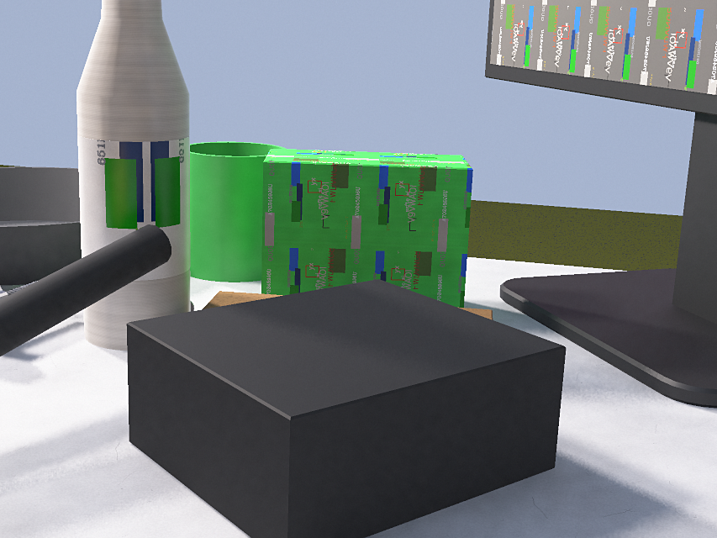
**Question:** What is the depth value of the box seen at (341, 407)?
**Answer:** roughly 34.4 cm

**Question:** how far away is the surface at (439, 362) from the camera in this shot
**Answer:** roughly 38.9 cm

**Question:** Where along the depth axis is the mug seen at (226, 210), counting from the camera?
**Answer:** roughly 68.2 cm

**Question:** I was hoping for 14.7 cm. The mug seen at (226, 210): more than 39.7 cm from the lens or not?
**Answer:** yes

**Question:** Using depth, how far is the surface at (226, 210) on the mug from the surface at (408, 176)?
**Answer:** roughly 14.6 cm

